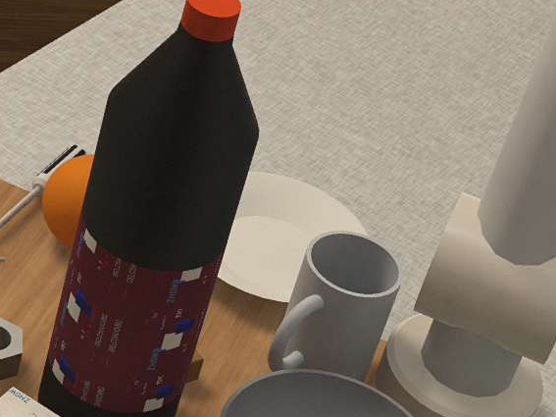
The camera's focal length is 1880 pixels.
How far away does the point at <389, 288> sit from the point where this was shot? 1249mm
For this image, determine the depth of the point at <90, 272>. 1090mm
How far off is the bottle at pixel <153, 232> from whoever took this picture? 1055mm
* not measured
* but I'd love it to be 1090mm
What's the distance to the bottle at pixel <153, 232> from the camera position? 1055mm
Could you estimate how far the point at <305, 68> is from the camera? 1566mm
